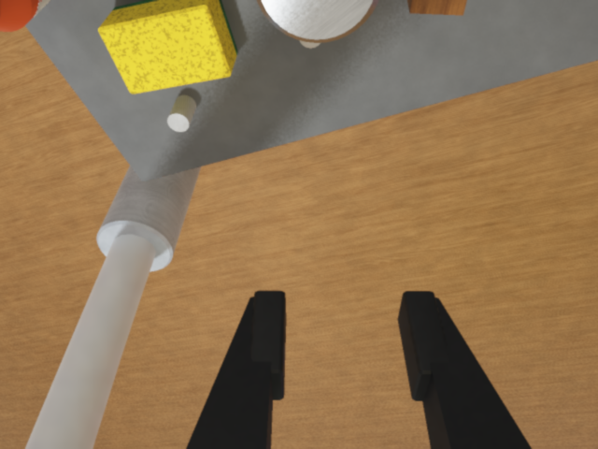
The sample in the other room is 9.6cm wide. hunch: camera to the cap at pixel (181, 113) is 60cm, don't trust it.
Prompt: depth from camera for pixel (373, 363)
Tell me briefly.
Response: It's about 210cm away.

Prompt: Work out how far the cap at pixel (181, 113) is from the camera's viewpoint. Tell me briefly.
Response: About 44.5cm from the camera.

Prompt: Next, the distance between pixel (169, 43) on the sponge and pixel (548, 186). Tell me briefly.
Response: Approximately 125.3cm.

